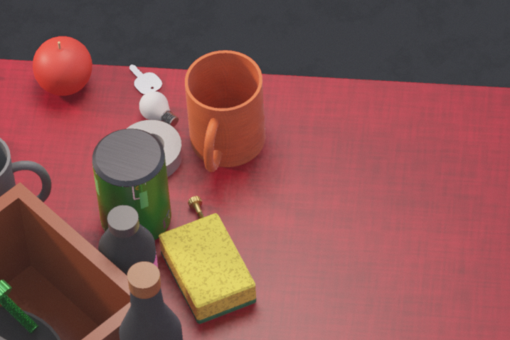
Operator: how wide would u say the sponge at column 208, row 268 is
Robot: 0.07 m
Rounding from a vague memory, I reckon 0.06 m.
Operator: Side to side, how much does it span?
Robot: 0.07 m
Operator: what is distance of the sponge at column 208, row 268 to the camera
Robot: 2.77 m
